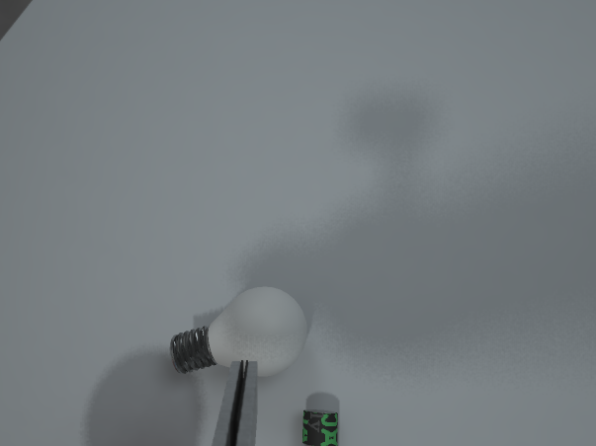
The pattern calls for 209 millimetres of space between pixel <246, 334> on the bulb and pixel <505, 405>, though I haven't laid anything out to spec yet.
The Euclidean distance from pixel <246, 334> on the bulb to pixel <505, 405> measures 159 millimetres.
